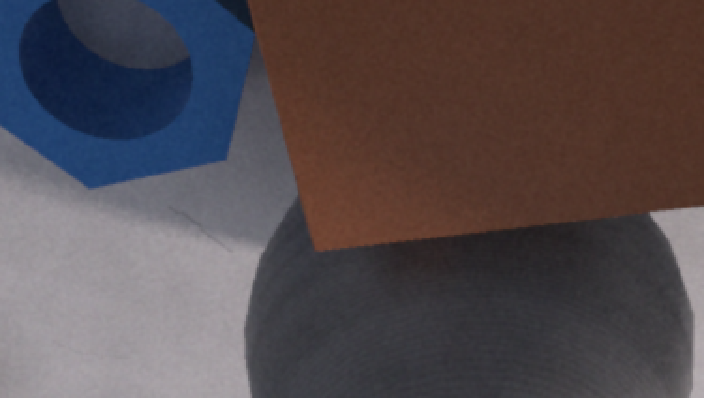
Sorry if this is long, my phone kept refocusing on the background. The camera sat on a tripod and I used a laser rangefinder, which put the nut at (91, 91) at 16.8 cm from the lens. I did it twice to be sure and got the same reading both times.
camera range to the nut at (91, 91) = 16.8 cm
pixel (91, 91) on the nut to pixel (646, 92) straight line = 9 cm
